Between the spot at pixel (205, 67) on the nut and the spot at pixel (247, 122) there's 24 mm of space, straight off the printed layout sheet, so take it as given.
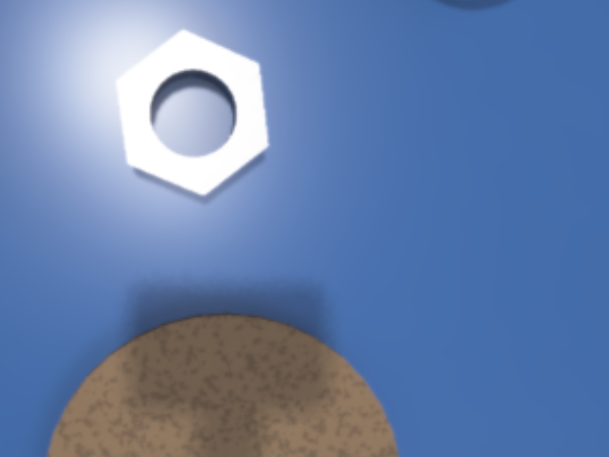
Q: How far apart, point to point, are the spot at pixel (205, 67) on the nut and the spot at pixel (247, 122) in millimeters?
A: 24
